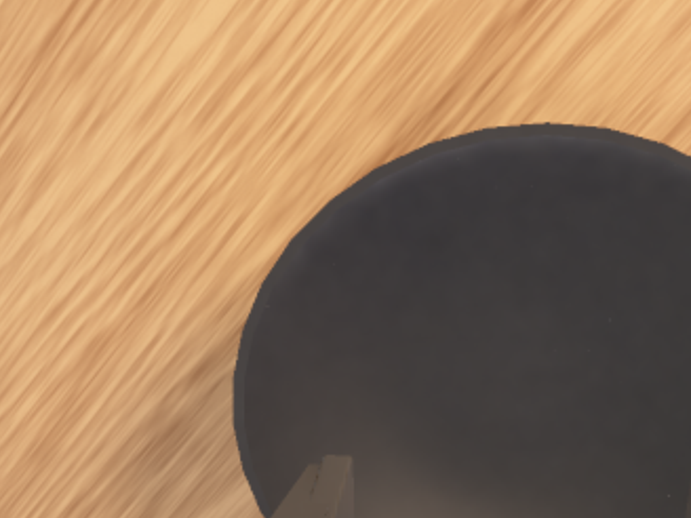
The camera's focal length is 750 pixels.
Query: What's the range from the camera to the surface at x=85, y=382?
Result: 26.3 centimetres.
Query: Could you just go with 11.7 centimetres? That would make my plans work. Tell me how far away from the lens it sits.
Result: 26.3 centimetres.
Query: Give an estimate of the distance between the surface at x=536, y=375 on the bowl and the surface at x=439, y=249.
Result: 5.4 centimetres.
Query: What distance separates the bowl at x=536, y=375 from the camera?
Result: 23.6 centimetres.
